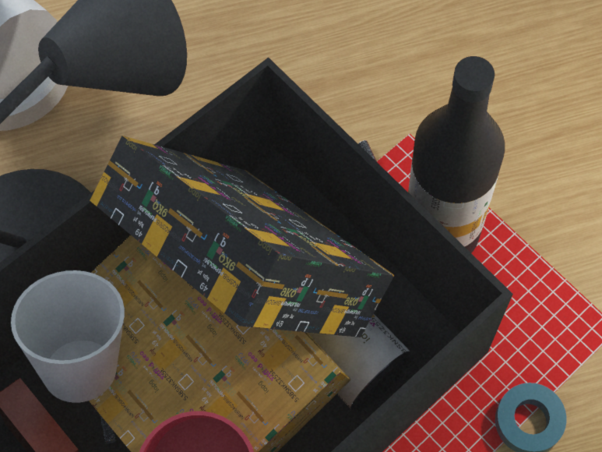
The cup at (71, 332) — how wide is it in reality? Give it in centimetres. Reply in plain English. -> For the cup at (71, 332), the width is 8.4 centimetres.
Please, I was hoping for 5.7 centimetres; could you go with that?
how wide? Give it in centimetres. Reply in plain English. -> For the cup at (71, 332), the width is 8.4 centimetres.
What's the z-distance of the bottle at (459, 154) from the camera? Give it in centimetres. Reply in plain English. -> Relative to the camera, the bottle at (459, 154) sits at a depth of 85.4 centimetres.
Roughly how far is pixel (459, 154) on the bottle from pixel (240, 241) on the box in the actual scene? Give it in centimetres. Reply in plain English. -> As the crow flies, pixel (459, 154) on the bottle to pixel (240, 241) on the box is 19.6 centimetres.
